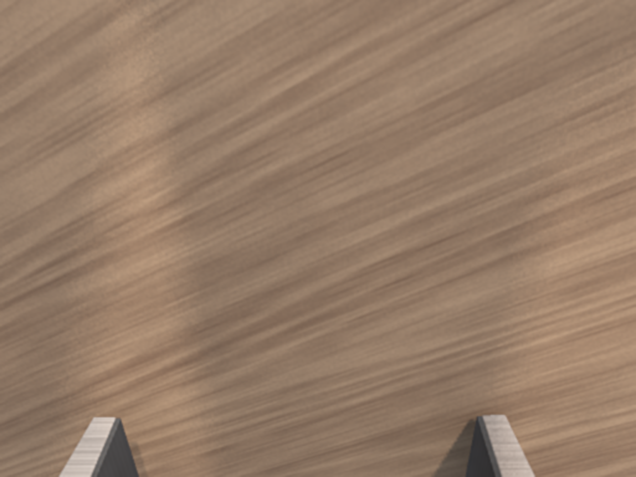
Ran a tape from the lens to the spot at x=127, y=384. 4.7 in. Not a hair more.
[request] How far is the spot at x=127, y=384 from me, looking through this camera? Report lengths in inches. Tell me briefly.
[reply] Based on your figure, 4.7 in.
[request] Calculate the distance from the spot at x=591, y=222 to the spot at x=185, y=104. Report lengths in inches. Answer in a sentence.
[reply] It comes to 2.9 in.
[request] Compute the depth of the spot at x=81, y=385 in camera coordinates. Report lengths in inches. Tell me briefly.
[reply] 4.7 in.
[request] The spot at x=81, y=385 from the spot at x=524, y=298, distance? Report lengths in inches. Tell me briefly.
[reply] Straight line: 3.9 in.
